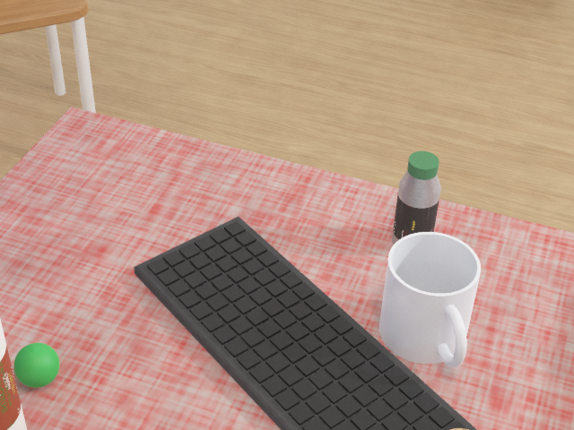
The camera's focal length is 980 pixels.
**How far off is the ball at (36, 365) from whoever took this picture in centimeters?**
85.4

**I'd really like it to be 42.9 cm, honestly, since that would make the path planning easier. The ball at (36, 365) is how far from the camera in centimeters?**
85.4

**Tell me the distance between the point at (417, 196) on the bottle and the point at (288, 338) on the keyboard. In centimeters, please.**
19.5

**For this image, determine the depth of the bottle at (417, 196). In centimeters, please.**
97.2

